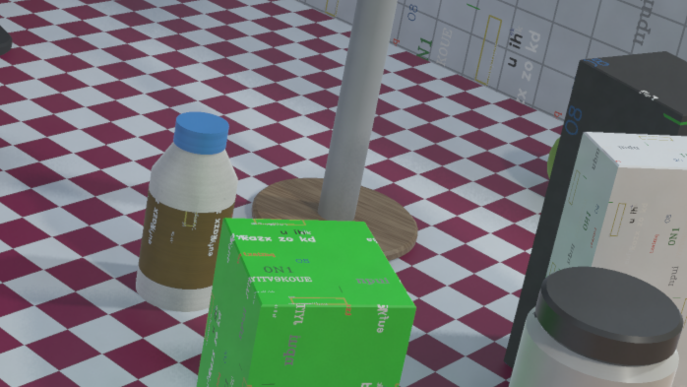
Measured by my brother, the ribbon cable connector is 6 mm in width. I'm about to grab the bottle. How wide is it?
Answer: It's about 47 mm across.
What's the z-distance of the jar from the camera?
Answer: Roughly 620 mm from the viewpoint.
